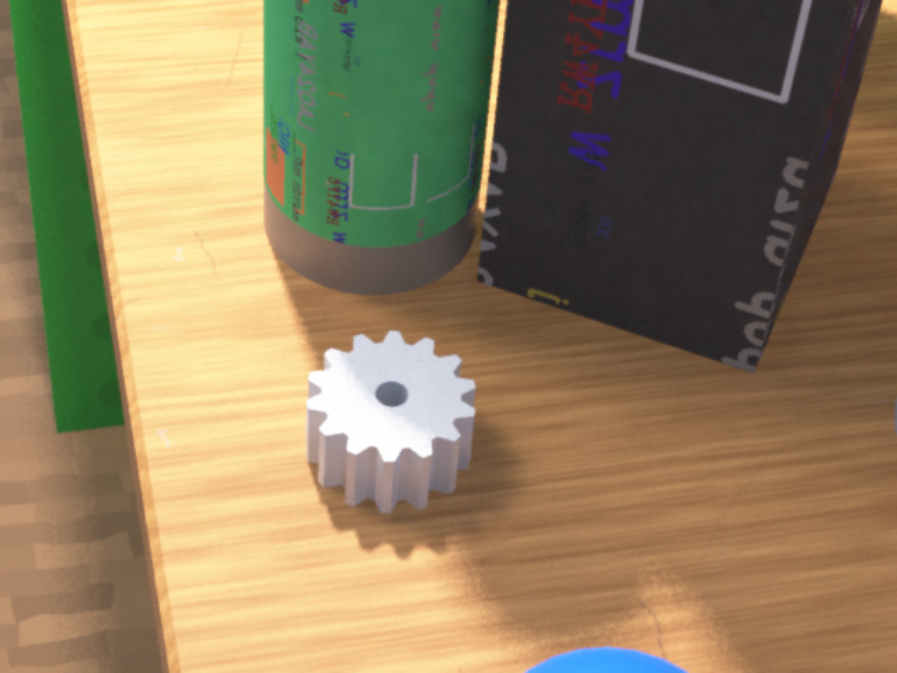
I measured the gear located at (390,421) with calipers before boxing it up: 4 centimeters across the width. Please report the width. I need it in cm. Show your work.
True size ≈ 4.0 cm (your figure)
Answer: 4.0 cm
